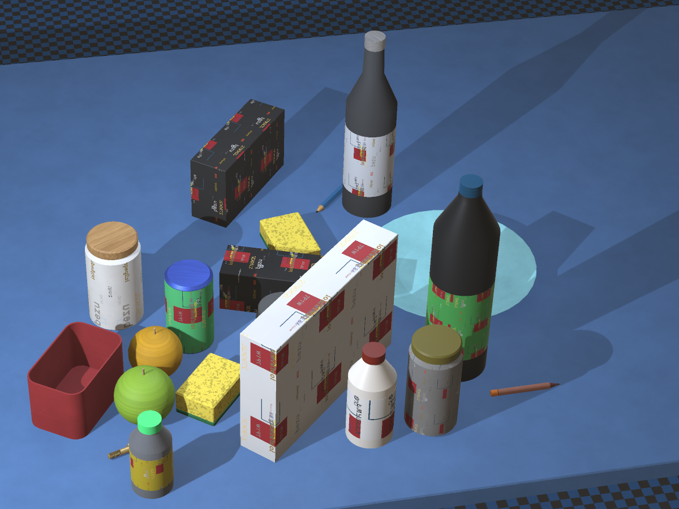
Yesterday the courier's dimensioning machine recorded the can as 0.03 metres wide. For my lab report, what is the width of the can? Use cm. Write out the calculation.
Real size ~ 3.0 cm (your figure)
Answer: 3.0 cm
